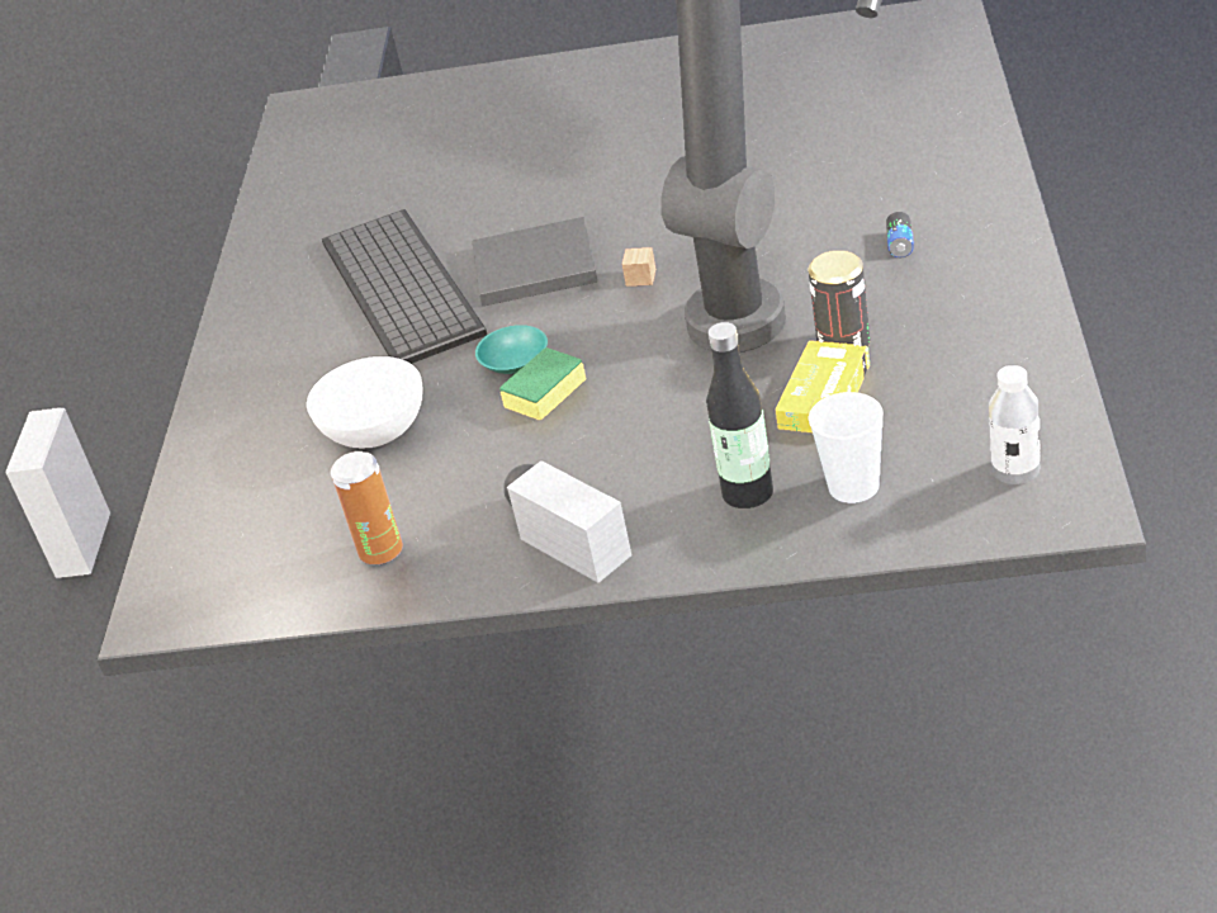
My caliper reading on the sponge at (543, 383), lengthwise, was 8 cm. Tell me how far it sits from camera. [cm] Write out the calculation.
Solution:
Physical size = 8.0 cm (as stated)
Edges: (513, 410), (571, 356)
Size in the image = sqrt((571 - 513)^2 + (410 - 356)^2) = 79 px
Focal length ≈ 1920 px
Depth = focal length * physical size / size in the image = 1920 * 8.0 / 79 = 194.4 cm
